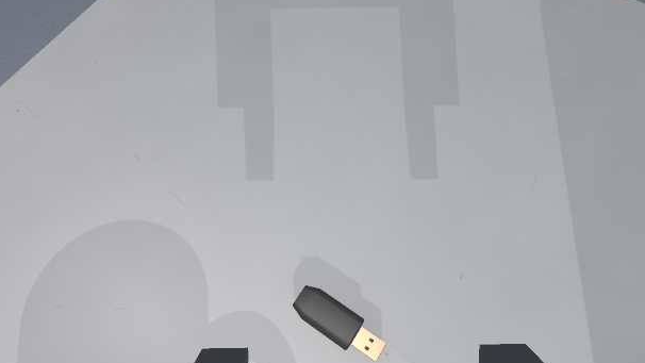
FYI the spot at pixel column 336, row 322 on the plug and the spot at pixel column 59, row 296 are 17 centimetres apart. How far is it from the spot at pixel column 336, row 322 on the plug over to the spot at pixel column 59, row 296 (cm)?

17 centimetres

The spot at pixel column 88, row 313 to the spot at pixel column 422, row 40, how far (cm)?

30 centimetres

